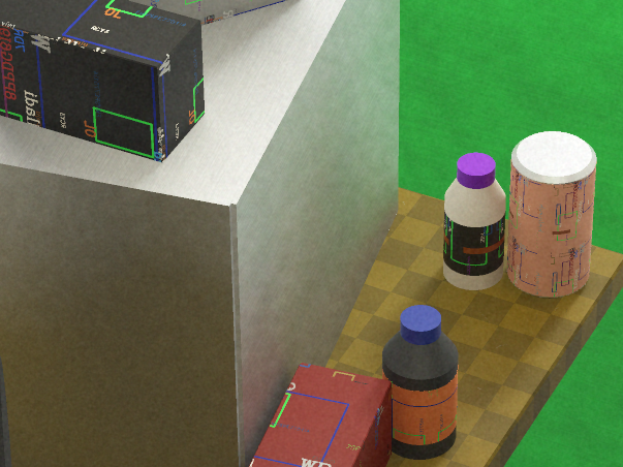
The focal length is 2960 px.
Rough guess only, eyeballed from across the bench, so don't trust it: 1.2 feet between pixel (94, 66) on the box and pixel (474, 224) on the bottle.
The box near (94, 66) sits 6.5 feet from the camera.
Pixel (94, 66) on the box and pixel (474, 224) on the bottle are 1.5 feet apart.
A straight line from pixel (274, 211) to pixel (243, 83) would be 0.3 feet long.
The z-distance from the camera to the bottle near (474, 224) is 7.6 feet.
